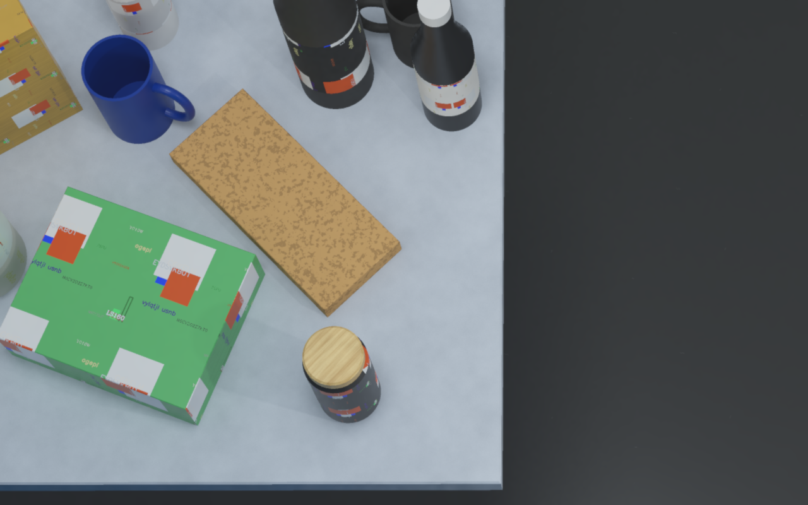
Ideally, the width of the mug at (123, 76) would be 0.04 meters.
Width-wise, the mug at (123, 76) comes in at 0.07 meters.
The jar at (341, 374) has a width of 0.06 meters.
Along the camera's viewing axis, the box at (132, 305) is 2.04 meters out.
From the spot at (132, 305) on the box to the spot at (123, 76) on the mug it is 0.26 meters.
